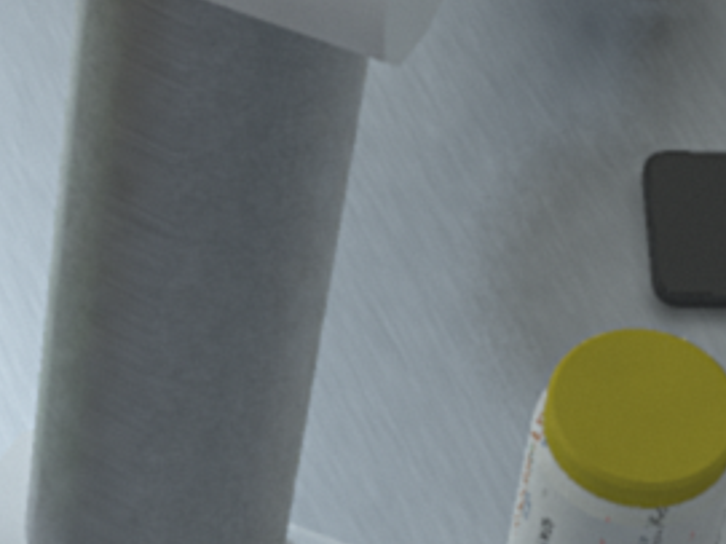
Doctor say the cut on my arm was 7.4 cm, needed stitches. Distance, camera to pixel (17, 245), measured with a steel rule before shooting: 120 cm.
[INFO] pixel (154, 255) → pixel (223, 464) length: 6.8 cm
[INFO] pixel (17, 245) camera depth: 120 cm
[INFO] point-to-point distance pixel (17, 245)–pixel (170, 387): 35.5 cm
